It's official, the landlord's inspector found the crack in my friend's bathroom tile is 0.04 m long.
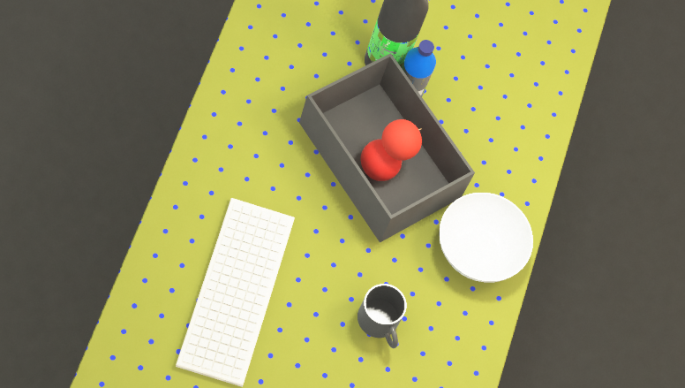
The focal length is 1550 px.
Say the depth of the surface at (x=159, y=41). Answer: ~3.89 m.
